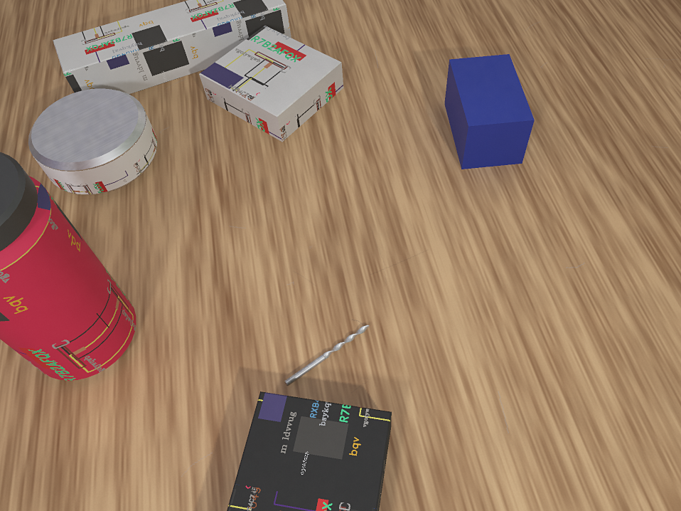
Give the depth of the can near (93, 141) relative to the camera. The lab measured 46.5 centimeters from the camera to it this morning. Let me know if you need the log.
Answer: 46.5 centimeters
